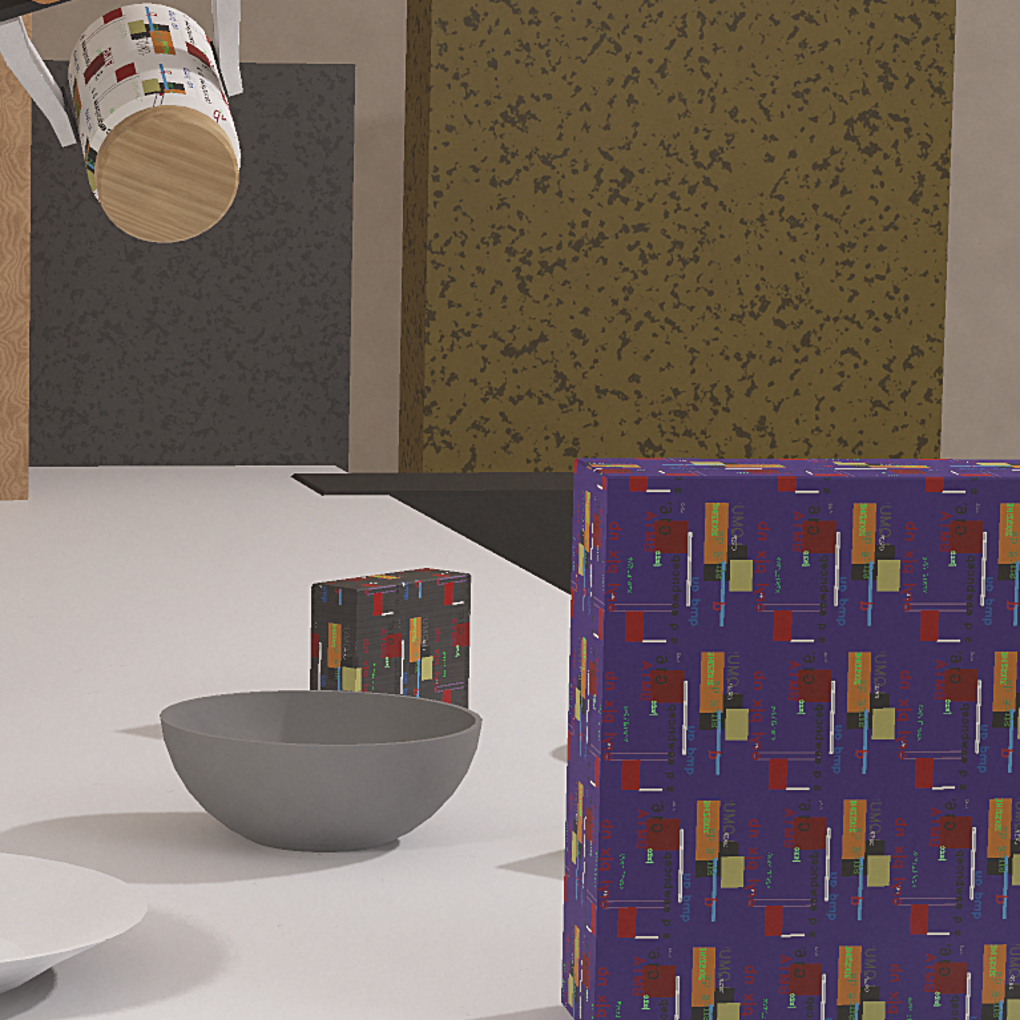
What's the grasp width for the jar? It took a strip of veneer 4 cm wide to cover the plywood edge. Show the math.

Distance from the camera ≈ 182.9 cm
Edges: (80, 137), (227, 108)
Apparent size = √((227 - 80)² + (137 - 108)²) = 150 px
Focal length ≈ 3810 px
True size = distance from the camera · apparent size / focal length = 182.9 · 150 / 3810 = 7.2 cm
